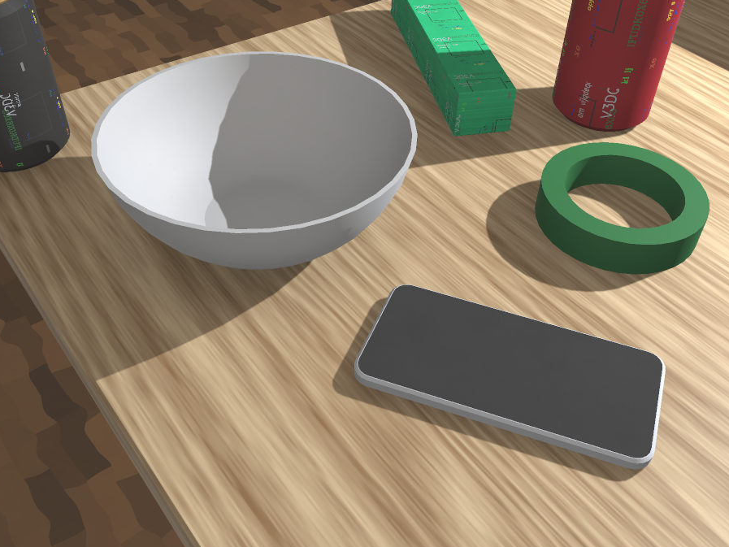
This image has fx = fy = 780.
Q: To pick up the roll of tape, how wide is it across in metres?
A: 0.101 m
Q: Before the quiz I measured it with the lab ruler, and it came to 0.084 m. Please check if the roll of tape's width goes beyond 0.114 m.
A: No
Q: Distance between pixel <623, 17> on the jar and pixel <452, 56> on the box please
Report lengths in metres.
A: 0.107 m
